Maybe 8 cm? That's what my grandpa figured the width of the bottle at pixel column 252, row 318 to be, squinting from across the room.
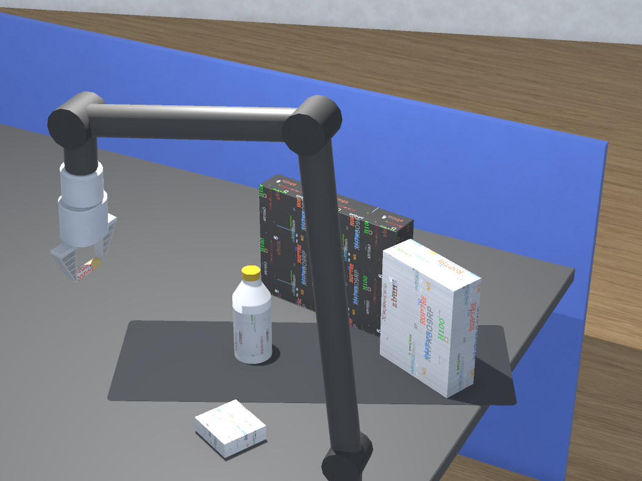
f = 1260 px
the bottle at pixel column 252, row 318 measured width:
6 cm.
